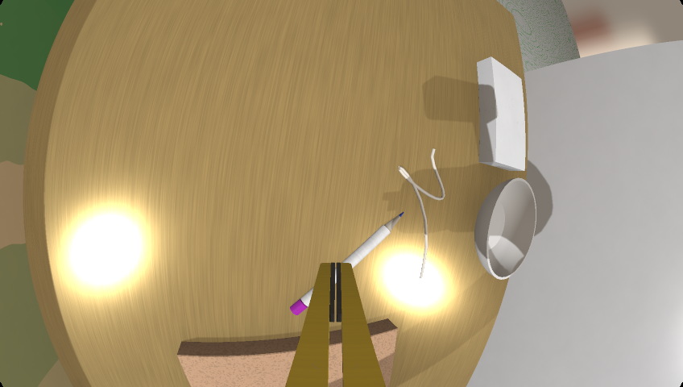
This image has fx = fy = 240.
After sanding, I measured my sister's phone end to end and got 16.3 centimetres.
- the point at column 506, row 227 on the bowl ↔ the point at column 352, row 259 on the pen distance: 22.9 centimetres
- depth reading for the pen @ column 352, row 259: 19.8 centimetres
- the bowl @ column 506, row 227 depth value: 27.5 centimetres
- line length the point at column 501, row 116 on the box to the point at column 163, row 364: 45.1 centimetres
